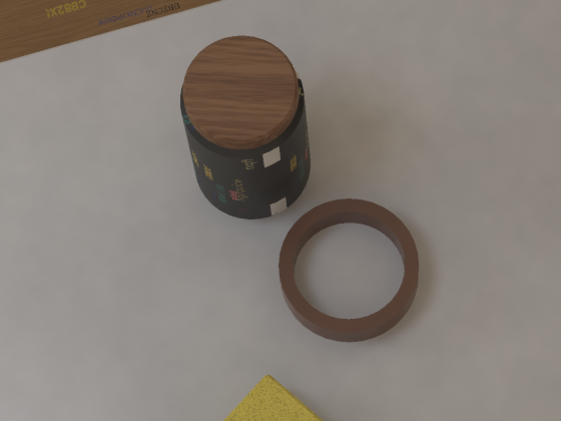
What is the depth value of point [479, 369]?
5 feet
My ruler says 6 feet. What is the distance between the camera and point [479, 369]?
6 feet
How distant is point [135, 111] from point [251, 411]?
1 foot
